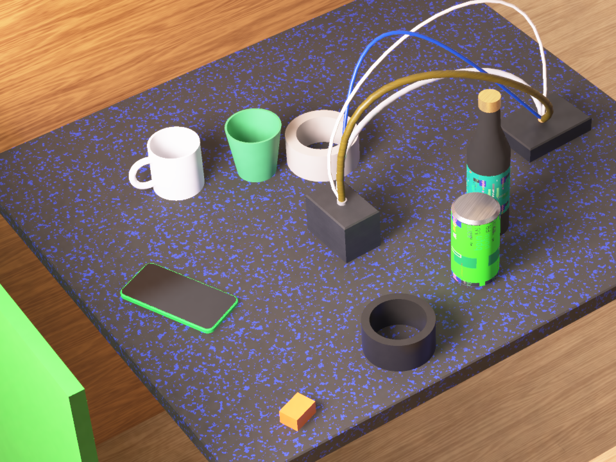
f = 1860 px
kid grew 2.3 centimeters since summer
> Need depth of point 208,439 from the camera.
237 centimeters
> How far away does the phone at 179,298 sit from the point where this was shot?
256 centimeters
